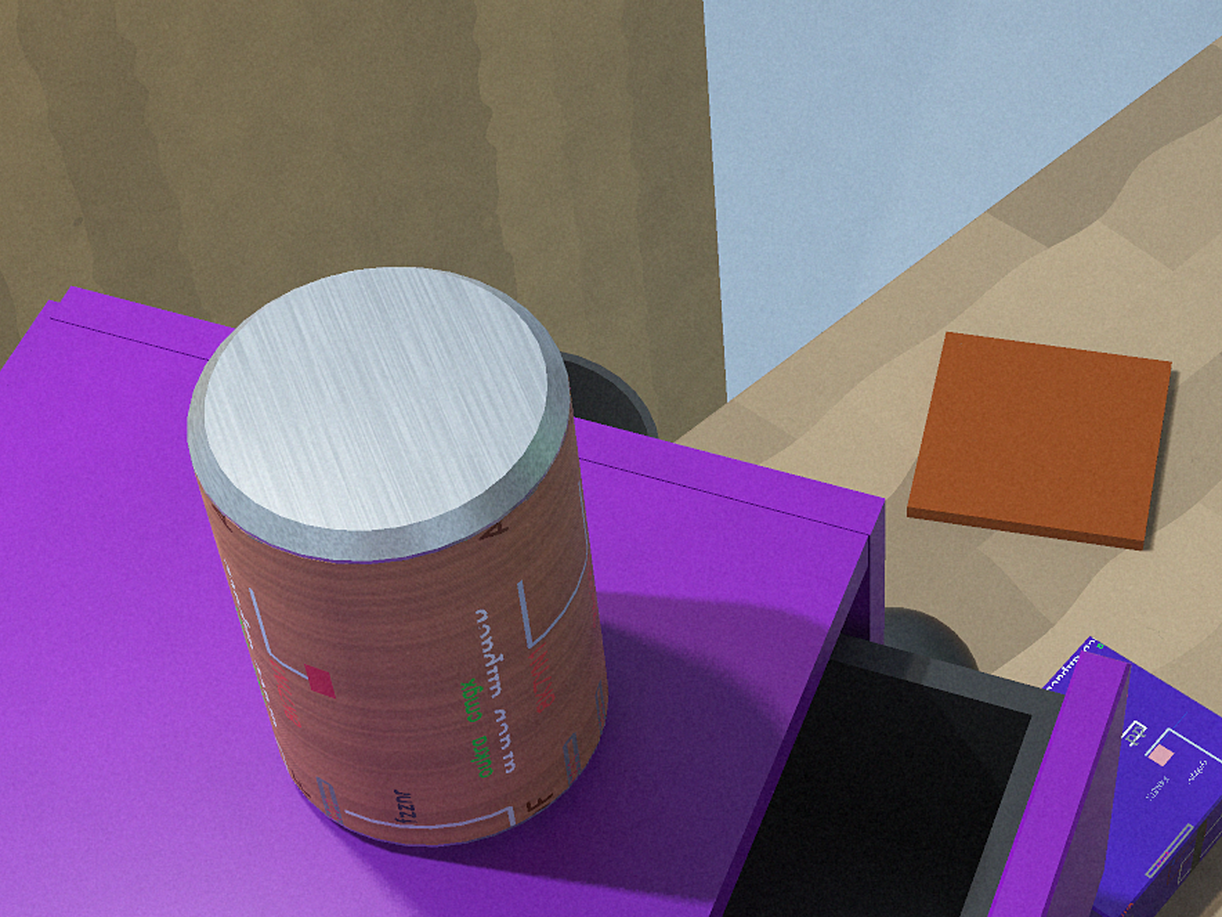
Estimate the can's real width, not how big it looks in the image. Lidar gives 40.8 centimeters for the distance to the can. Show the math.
Distance from the camera ≈ 40.8 cm, as given
Edges: (226, 580), (588, 533)
Size in the image = √((588 - 226)² + (580 - 533)²) = 365 px
Focal length ≈ 2800 px
Actual size = distance from the camera · size in the image / focal length = 40.8 · 365 / 2800 = 5.3 cm
